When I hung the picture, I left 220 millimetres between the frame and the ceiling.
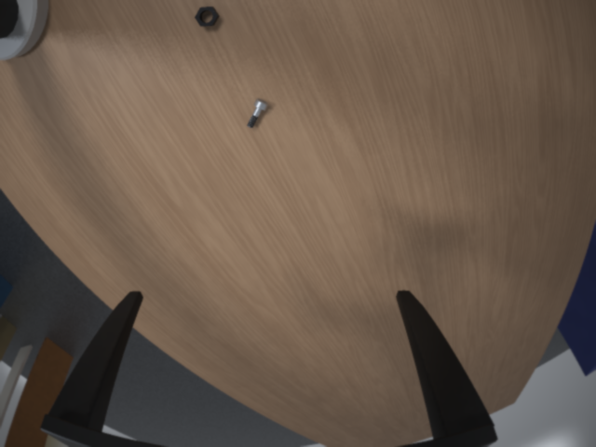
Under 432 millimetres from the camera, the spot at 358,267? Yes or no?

yes

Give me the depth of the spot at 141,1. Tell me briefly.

Relative to the camera, the spot at 141,1 sits at a depth of 183 millimetres.

